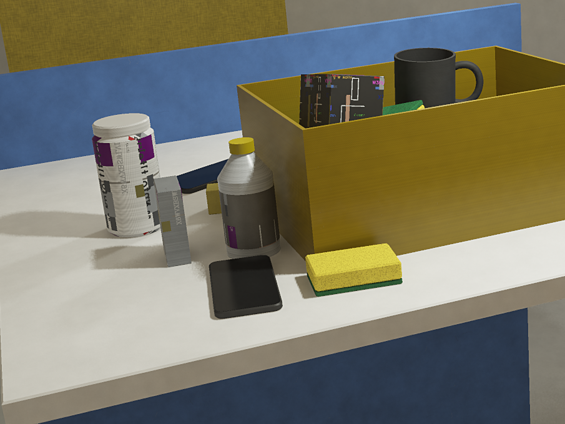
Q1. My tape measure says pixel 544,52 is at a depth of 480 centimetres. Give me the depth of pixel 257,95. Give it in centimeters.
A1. About 160cm.

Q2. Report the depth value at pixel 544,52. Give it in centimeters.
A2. 480cm.

